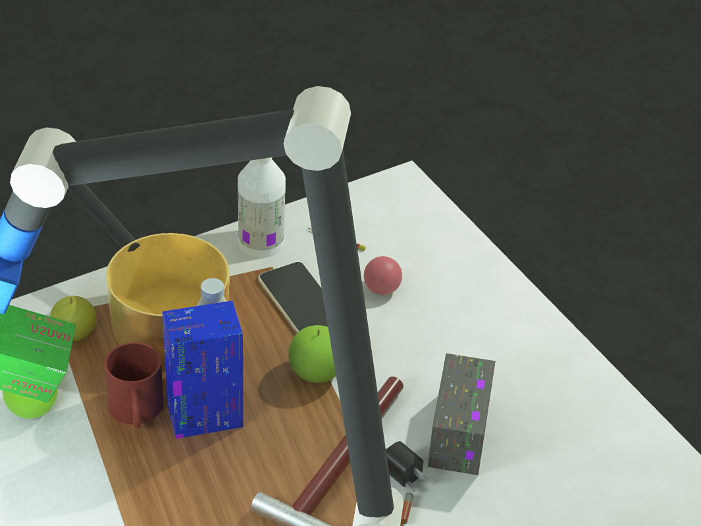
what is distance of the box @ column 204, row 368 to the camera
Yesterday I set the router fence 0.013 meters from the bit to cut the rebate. 1.97 meters
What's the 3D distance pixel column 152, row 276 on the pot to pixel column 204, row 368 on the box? 0.32 meters
